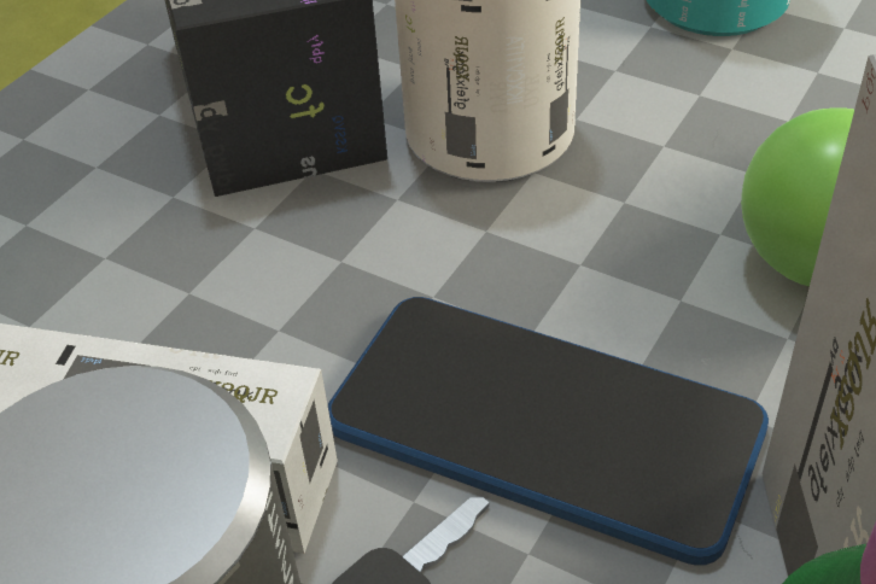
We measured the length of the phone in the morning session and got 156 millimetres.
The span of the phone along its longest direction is 156 millimetres.
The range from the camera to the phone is 442 millimetres.
